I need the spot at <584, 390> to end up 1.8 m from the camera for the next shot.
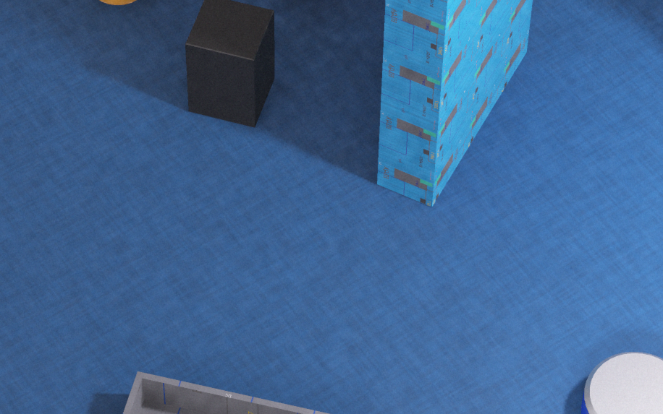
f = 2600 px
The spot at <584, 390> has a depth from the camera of 2.1 m.
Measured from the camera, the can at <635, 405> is 2.1 m away.
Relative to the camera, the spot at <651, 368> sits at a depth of 2.1 m.
